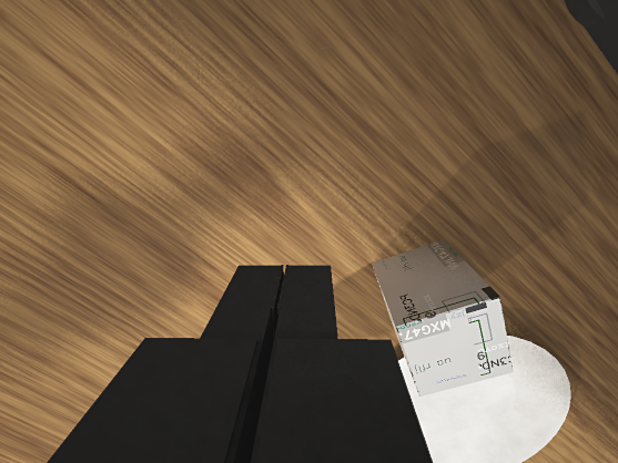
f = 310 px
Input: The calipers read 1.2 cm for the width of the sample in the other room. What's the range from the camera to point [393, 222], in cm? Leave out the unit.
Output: 27.2
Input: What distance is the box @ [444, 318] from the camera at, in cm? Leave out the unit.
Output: 19.9
